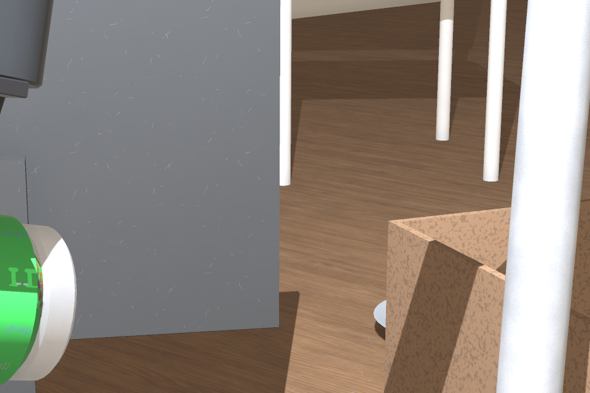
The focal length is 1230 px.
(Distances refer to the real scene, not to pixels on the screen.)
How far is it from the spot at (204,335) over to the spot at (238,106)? 421 mm
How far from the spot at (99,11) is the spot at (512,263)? 471 mm
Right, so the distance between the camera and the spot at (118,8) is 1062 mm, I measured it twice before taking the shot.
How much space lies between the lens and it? 1062 mm
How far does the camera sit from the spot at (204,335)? 1441 mm
